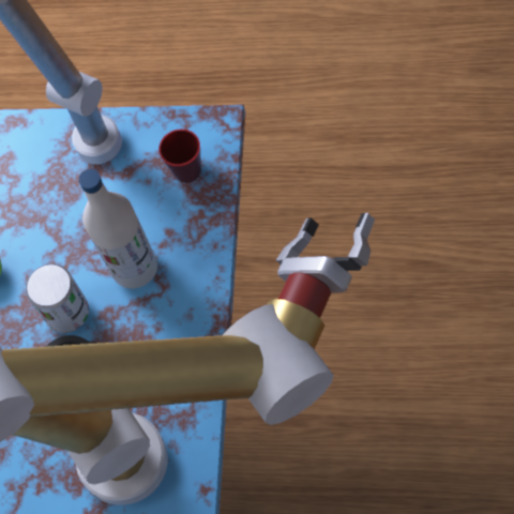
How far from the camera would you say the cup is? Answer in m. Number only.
2

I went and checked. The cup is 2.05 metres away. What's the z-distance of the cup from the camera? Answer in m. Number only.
2.05

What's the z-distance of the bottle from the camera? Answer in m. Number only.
1.81

